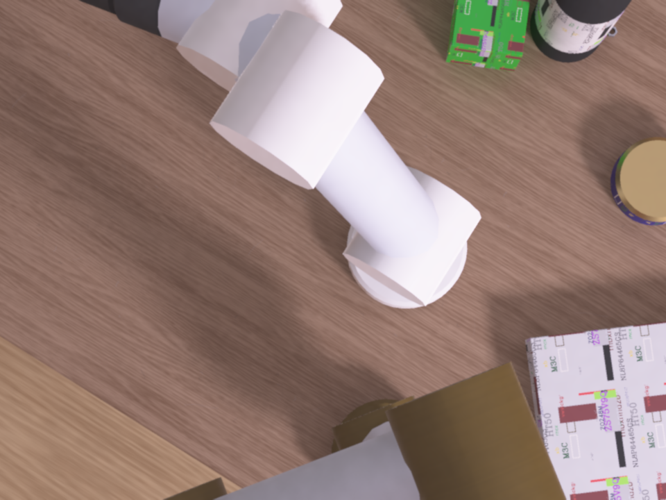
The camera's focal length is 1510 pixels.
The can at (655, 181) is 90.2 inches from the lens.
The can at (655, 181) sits 90.2 inches from the camera.
